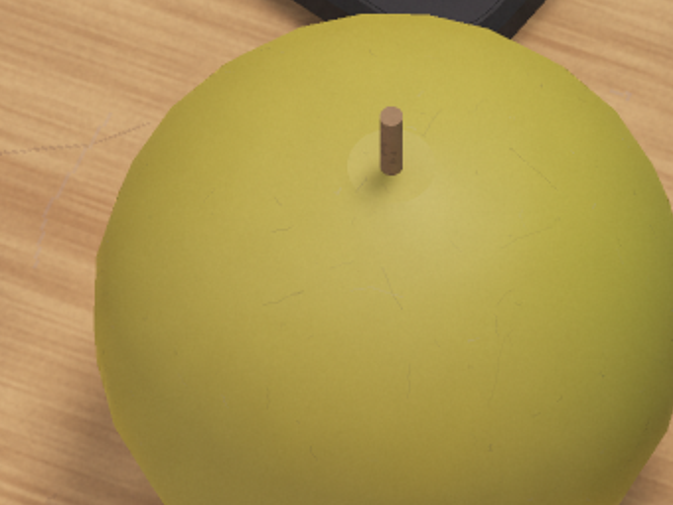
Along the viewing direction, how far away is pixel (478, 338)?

75.1 cm

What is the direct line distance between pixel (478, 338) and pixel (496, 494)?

1.8 cm

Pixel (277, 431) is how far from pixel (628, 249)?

4.4 cm

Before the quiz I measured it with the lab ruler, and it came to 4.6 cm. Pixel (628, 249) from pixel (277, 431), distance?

4.6 cm

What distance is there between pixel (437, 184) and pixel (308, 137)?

1.6 cm

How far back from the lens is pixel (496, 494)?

79.2 cm

